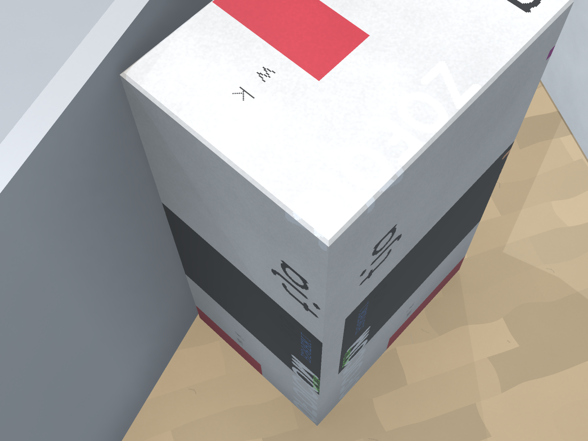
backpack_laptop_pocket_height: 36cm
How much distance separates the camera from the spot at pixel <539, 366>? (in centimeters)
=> It's 32.3cm away.
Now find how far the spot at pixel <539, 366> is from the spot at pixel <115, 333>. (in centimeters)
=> The distance is about 16.8cm.
